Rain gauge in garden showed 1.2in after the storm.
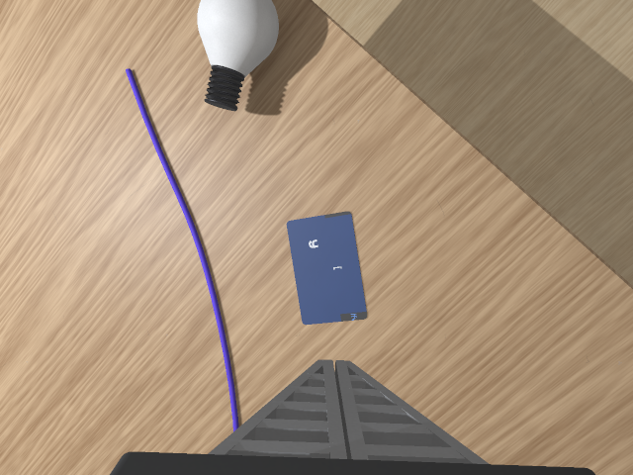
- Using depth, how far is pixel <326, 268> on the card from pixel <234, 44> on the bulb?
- Between pixel <326, 268> on the card and pixel <234, 44> on the bulb, the distance is 7in.
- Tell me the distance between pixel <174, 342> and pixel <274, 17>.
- The straight-line distance between pixel <174, 342> and pixel <274, 17> is 11in.
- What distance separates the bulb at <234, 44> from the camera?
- The depth of the bulb at <234, 44> is 11in.
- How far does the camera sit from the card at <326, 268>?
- The distance from the camera to the card at <326, 268> is 13in.
